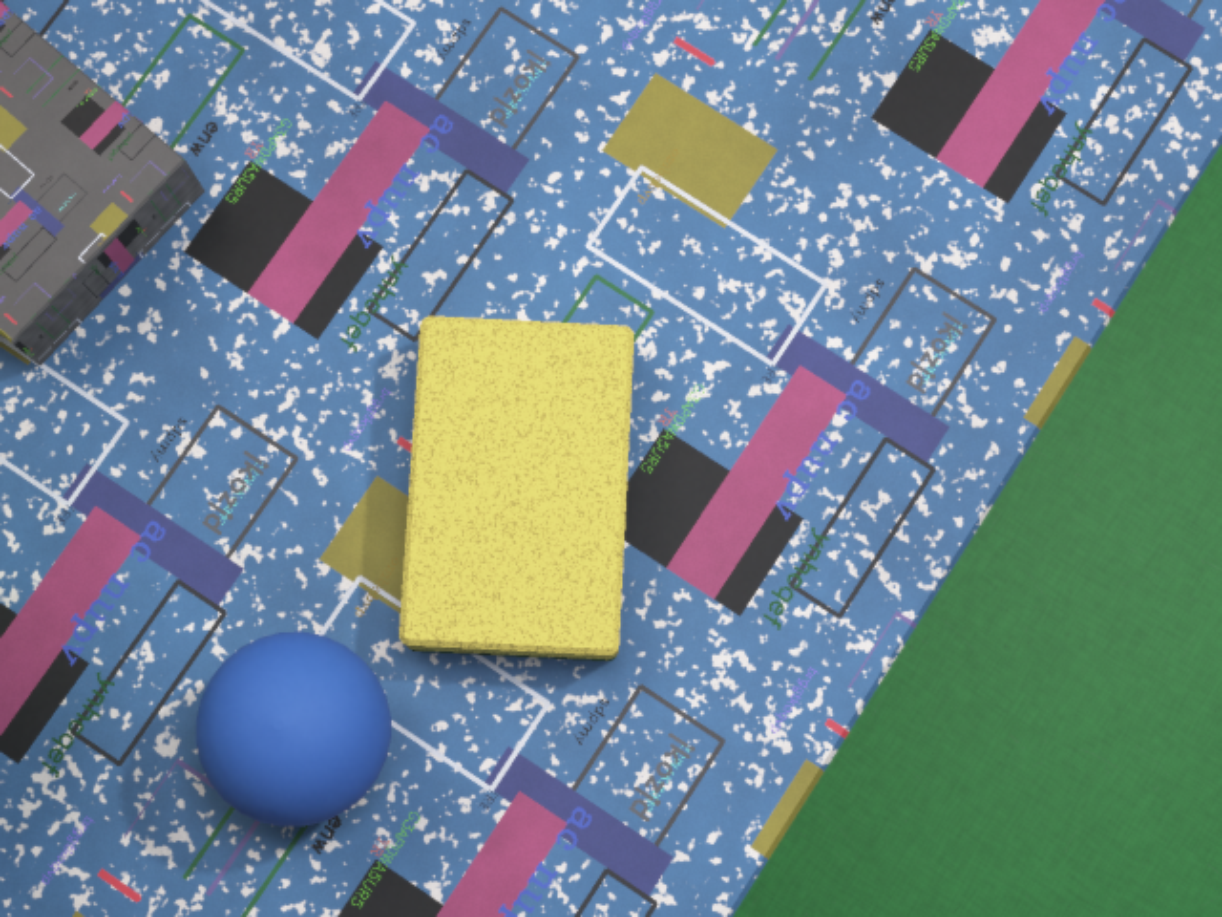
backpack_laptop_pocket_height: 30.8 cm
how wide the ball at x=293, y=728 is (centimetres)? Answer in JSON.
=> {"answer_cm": 6.1}
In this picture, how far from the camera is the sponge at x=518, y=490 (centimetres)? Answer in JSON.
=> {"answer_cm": 67.1}
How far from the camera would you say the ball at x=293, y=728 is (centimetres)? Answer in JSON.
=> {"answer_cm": 62.2}
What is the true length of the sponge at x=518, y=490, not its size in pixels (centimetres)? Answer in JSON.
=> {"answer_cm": 11.4}
